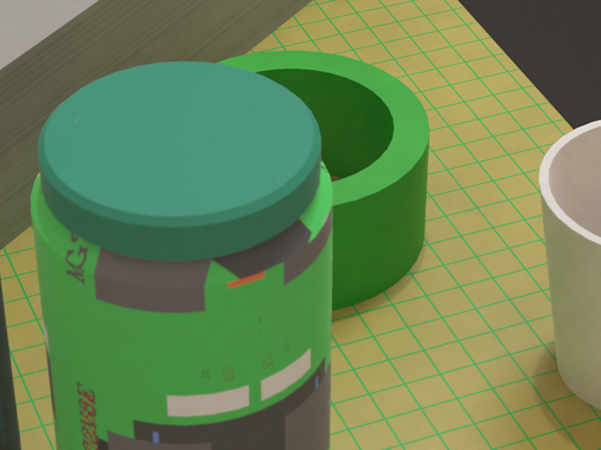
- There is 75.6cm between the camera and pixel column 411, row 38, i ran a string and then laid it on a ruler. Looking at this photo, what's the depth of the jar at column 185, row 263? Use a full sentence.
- The scene depth at the jar at column 185, row 263 is 46.2cm.
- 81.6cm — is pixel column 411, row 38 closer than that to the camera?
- yep
